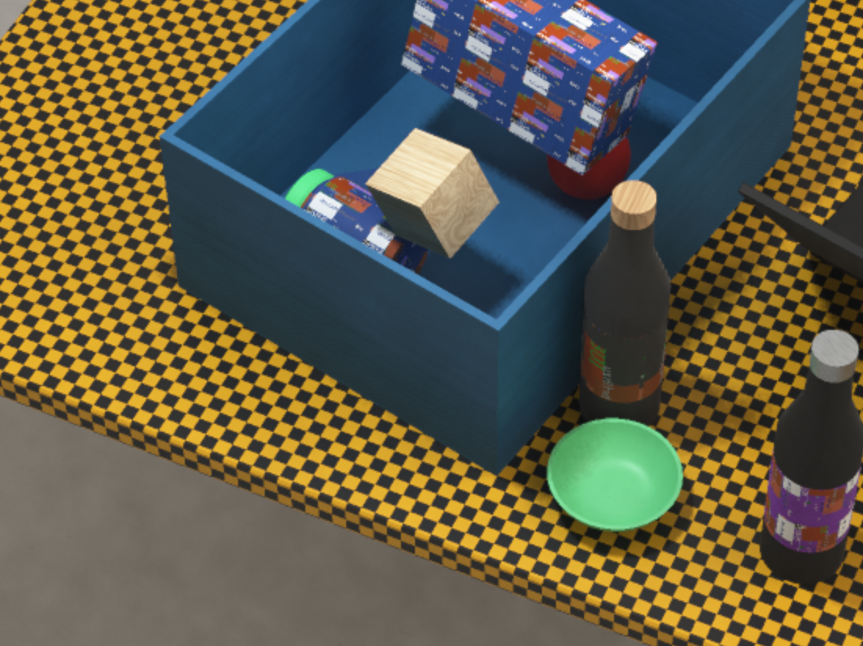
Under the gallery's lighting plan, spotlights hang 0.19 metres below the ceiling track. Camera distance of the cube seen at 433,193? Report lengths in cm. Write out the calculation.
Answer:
Physical span ≈ 8.2 cm
Edge pixels: (390, 155), (475, 229)
Apparent span = √((475 − 390)² + (229 − 155)²) = 113 px
Focal length ≈ 2750 px
Depth = focal length × physical span / apparent span = 2750 × 8.2 / 113 = 199.6 cm
